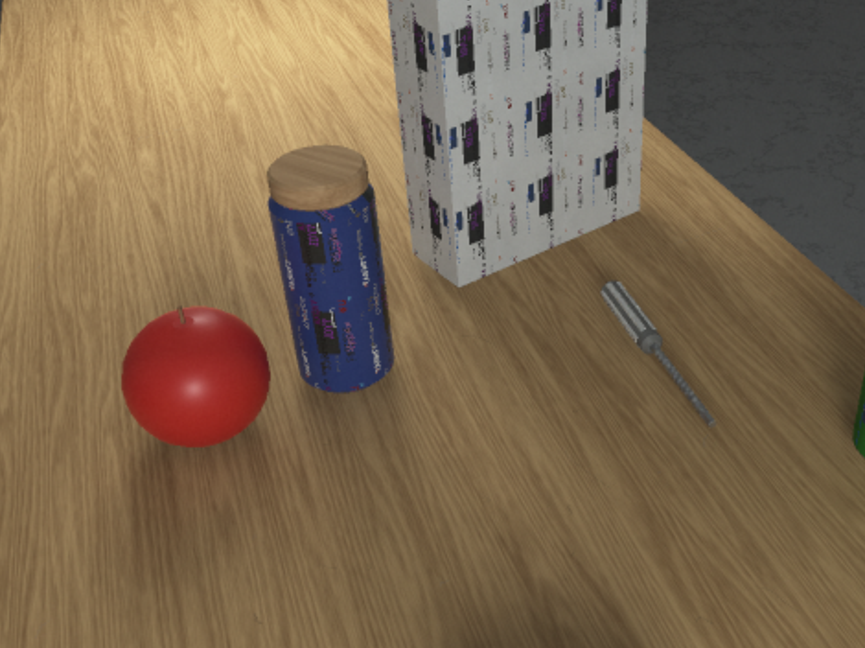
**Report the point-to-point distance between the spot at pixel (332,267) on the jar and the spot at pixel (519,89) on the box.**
7.5 in.

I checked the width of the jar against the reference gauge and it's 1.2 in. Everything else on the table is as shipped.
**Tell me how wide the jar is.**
1.2 in.

